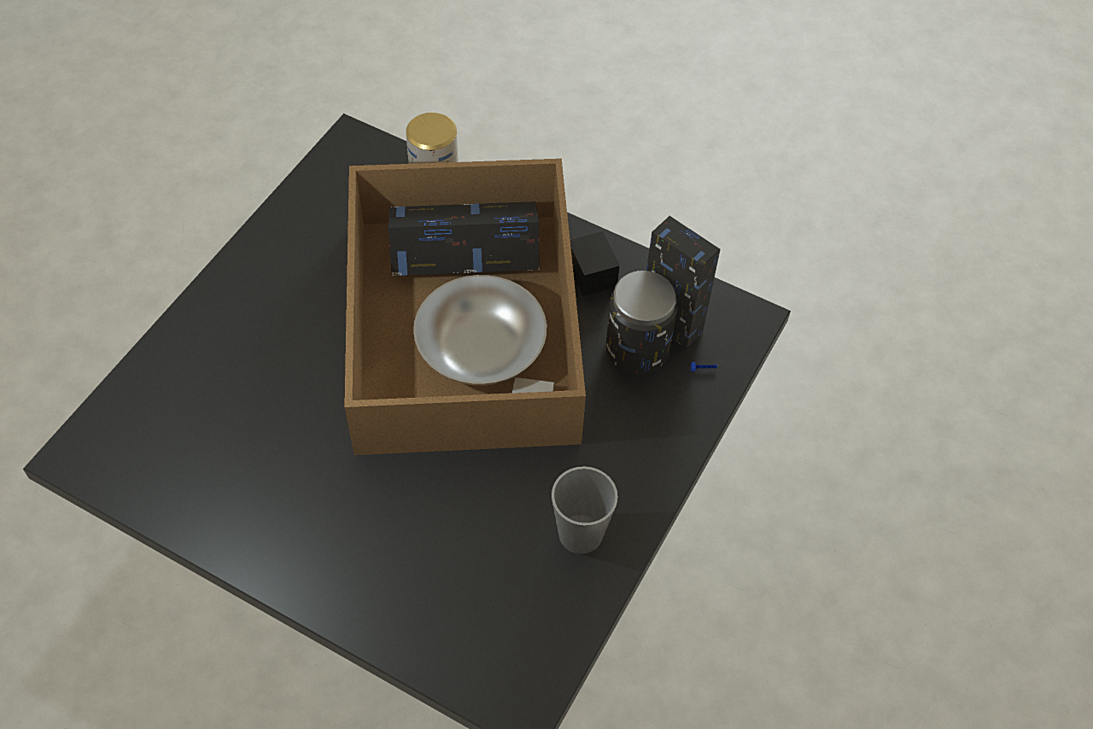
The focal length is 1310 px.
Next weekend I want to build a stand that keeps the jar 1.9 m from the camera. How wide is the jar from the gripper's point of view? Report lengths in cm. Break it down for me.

Distance ≈ 171.8 cm
Edges: (609, 318), (674, 326)
Size in pixels = √((674 - 609)² + (326 - 318)²) = 65 px
True size = distance · size in pixels / focal length = 171.8 · 65 / 1310 = 8.5 cm
